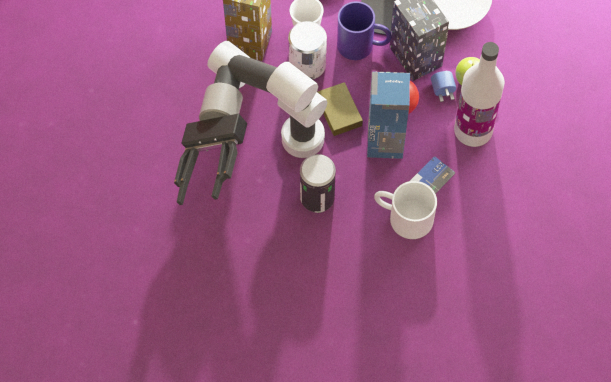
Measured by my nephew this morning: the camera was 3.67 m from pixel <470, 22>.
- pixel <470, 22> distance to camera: 3.67 m.
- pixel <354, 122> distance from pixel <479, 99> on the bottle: 0.35 m.
